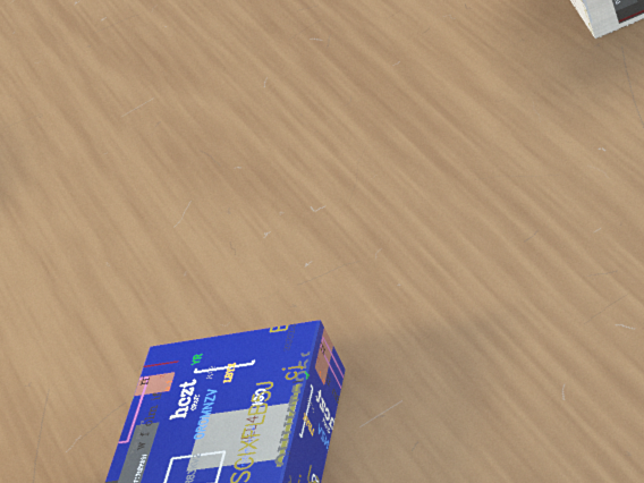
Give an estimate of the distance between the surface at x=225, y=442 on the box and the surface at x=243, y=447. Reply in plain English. Around 0.008 m.
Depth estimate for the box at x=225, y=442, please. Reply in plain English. Approximately 0.585 m.
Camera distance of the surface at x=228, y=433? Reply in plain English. Estimated at 0.588 m.
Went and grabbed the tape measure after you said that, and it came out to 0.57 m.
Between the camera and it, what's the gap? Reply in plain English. I'll go with the given 0.57 m.
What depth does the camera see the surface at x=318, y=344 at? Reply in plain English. 0.592 m.
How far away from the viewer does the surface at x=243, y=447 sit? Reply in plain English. 0.562 m from the camera.
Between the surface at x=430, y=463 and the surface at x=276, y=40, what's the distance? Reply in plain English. It comes to 0.299 m.
